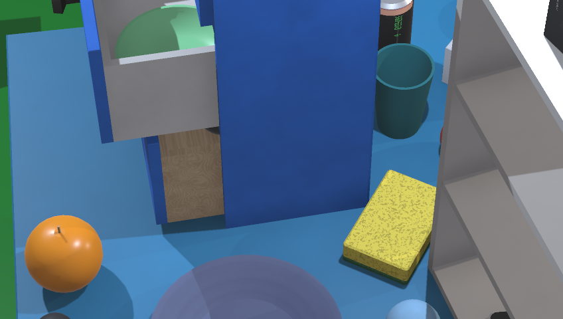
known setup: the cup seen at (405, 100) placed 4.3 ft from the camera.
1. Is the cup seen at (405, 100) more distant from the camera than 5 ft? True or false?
False.
